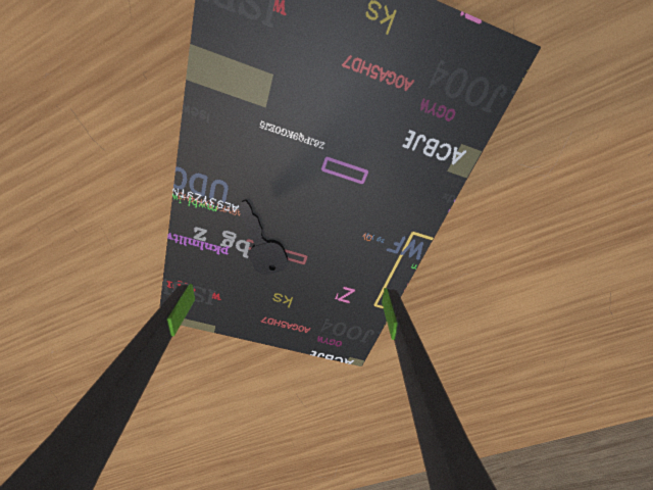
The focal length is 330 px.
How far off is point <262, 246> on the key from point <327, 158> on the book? ~5.8 centimeters
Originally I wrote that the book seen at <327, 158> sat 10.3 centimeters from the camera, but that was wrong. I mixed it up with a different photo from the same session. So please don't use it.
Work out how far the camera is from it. ~15.8 centimeters
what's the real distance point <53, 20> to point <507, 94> ~19.7 centimeters
